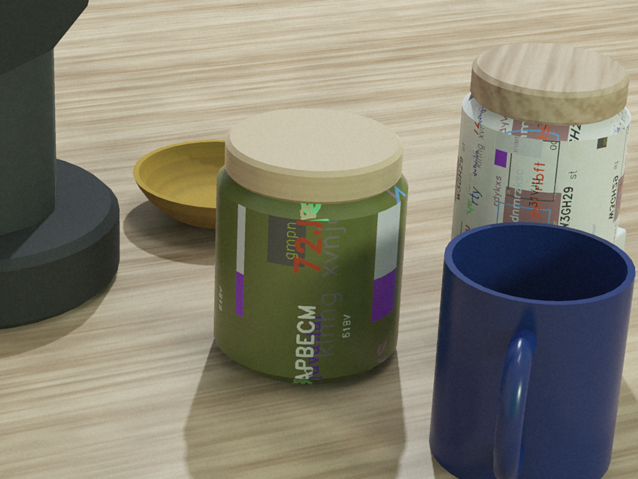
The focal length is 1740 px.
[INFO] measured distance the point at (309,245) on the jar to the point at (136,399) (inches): 3.9
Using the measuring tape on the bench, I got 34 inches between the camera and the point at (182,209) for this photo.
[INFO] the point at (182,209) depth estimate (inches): 34
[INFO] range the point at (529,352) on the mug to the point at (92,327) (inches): 9.3
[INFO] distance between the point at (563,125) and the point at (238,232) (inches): 5.6
